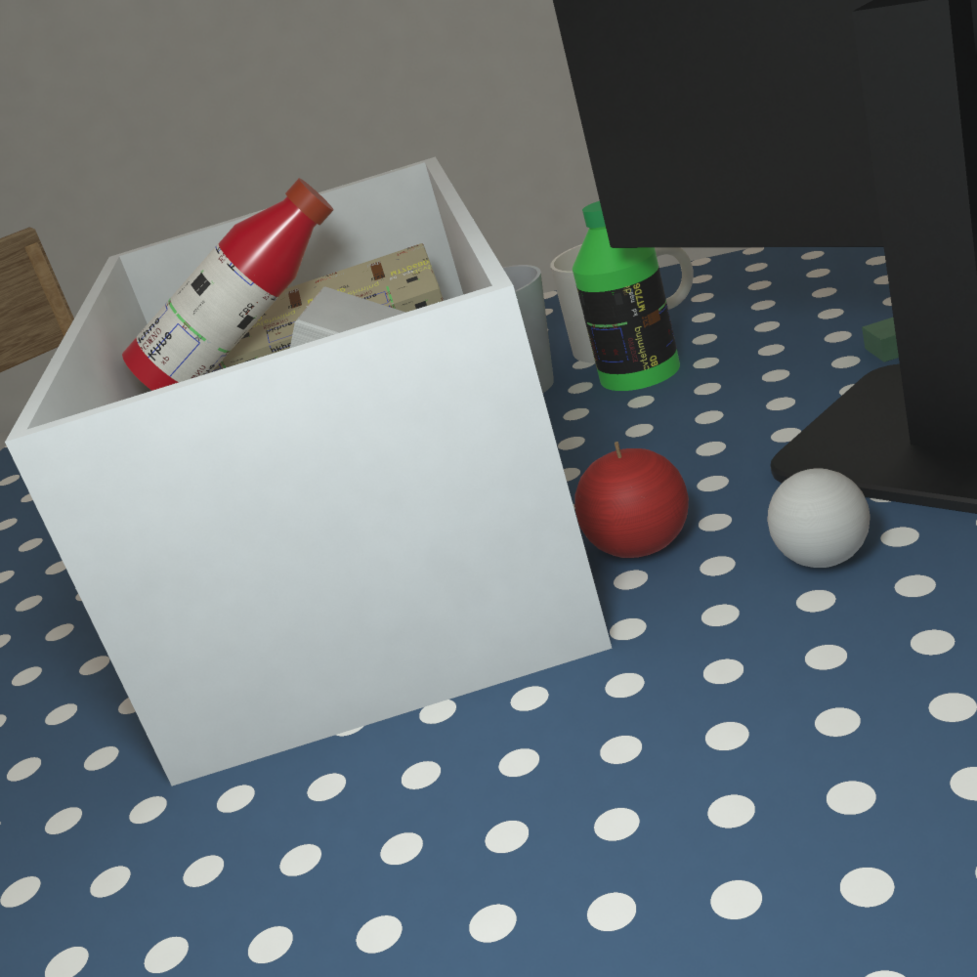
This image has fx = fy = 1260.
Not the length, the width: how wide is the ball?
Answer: 5.5 centimeters
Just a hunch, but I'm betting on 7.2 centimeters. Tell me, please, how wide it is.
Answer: 5.5 centimeters
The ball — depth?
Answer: 69.3 centimeters
